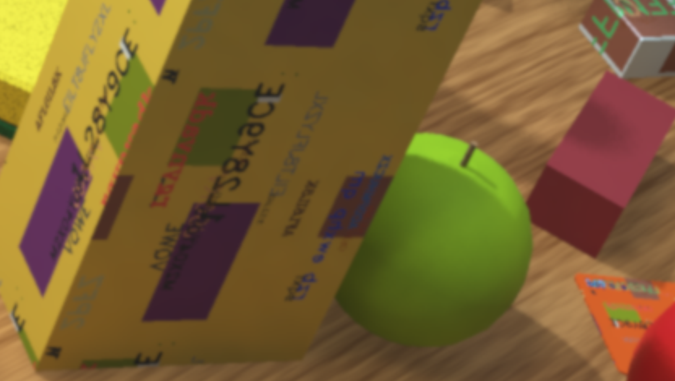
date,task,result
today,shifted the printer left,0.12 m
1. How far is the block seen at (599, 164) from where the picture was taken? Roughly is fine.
1.01 m
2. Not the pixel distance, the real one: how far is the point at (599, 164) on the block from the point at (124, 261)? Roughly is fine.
0.26 m
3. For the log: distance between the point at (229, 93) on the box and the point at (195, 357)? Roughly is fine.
0.12 m
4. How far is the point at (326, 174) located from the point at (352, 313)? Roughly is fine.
0.08 m
